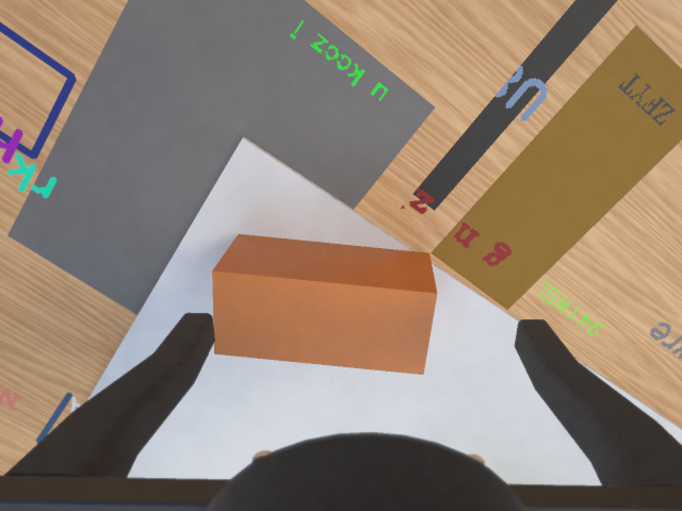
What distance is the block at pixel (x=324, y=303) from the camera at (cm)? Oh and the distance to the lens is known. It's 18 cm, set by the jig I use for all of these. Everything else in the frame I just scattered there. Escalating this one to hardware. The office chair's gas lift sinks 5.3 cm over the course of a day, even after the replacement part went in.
18
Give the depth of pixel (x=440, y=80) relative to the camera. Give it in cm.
18.3
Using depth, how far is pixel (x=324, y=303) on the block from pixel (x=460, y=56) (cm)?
9.7
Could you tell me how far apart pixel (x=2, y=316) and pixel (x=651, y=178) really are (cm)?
27.3
